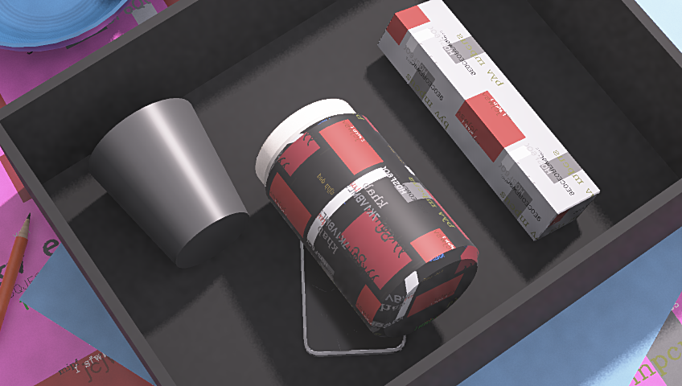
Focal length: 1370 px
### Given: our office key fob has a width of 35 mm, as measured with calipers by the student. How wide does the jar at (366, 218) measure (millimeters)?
86 mm

